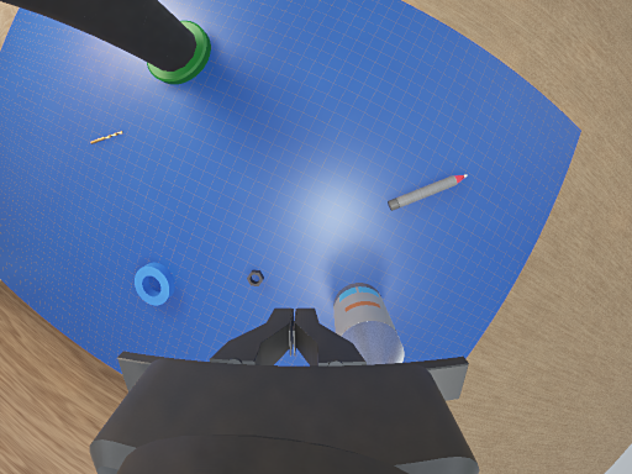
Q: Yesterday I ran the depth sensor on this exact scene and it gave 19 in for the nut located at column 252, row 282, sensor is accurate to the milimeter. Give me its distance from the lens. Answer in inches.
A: 19 in from the camera.
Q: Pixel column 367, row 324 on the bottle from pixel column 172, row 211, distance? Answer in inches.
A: Straight line: 13.5 in.
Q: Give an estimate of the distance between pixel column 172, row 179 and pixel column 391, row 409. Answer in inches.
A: It comes to 18.6 in.
